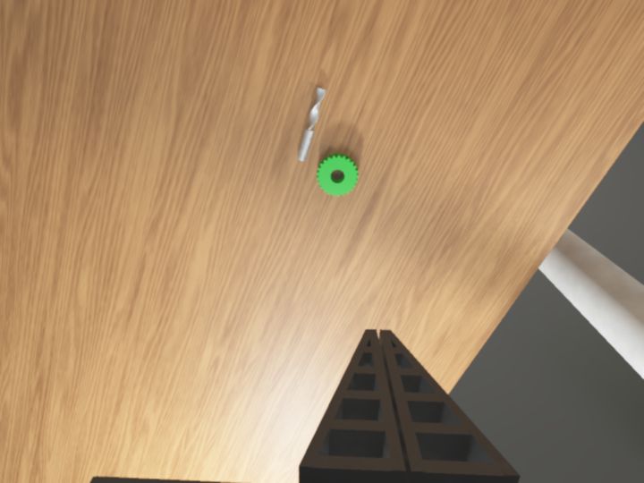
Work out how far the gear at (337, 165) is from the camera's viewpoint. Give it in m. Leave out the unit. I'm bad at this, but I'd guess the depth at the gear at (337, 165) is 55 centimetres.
0.422
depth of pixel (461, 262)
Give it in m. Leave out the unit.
0.479
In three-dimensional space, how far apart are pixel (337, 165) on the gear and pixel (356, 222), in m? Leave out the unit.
0.074
